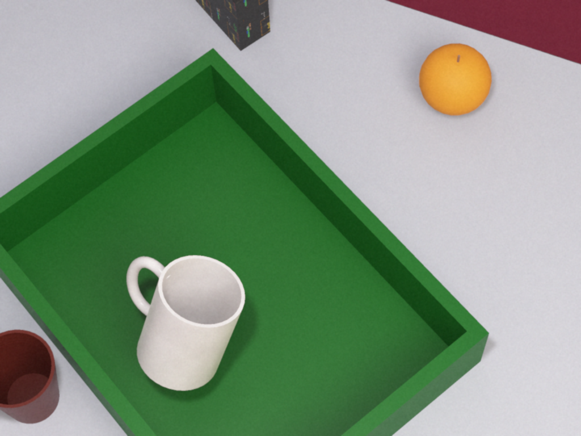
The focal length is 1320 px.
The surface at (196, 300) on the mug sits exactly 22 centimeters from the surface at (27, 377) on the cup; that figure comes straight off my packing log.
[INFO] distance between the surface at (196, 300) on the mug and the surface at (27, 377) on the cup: 22 centimeters
